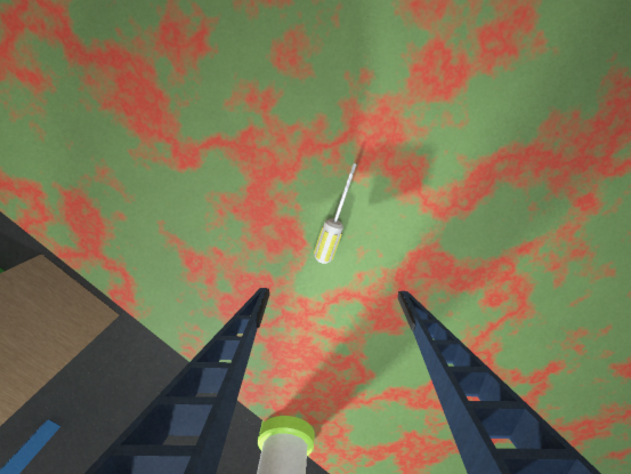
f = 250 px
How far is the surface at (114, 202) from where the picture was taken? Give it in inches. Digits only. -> 10.8
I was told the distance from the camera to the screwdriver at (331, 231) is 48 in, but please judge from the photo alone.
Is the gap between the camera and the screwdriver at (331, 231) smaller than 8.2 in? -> No
